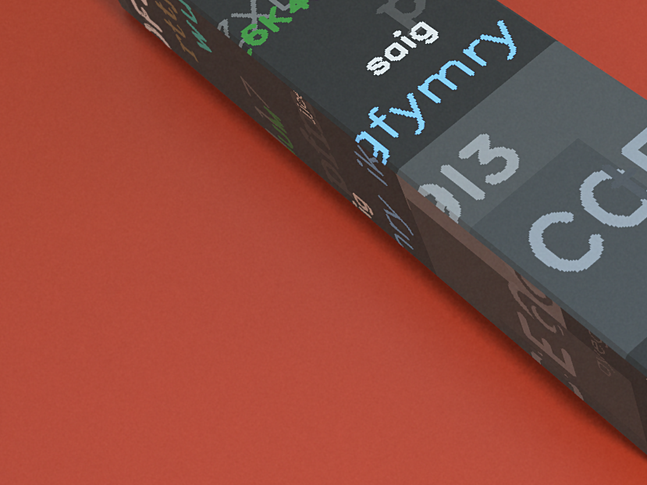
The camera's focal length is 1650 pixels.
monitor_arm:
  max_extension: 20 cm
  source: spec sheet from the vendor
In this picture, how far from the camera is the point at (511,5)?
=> About 37.4 cm.
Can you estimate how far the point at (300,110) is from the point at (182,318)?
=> About 5.1 cm, straight-line.
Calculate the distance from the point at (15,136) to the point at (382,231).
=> They're about 10.1 cm apart.
